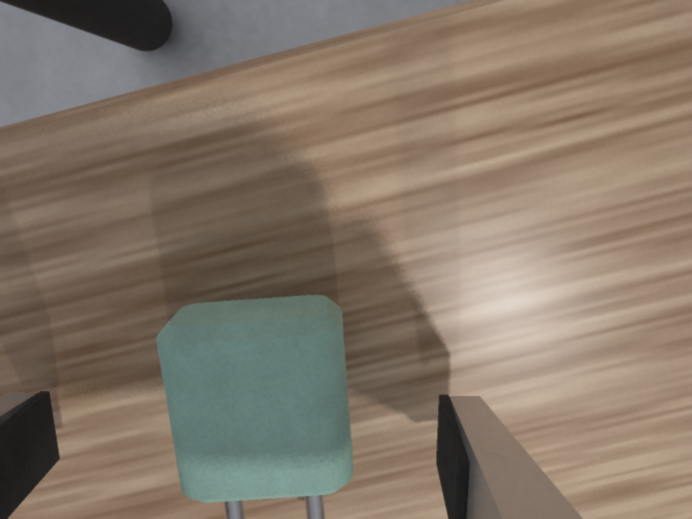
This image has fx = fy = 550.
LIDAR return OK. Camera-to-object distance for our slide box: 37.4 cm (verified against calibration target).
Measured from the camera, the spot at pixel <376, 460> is 13.9 cm away.
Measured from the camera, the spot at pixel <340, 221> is 12.4 cm away.
